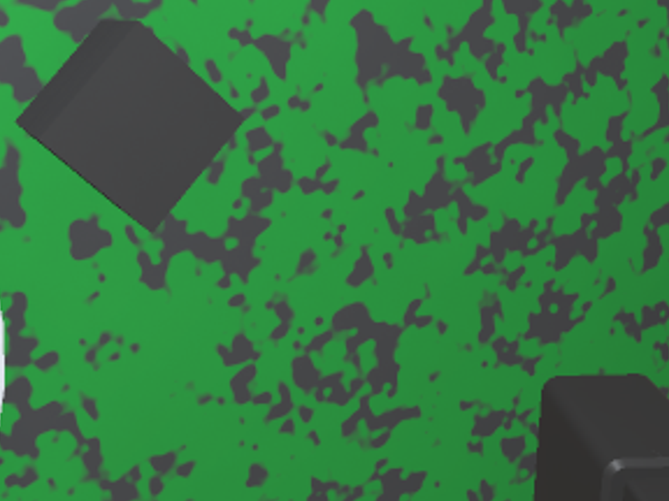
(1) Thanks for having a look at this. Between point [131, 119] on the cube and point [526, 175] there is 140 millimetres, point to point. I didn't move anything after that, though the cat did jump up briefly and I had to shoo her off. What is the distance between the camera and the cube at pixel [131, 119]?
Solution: 193 millimetres
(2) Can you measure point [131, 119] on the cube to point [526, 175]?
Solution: 140 millimetres
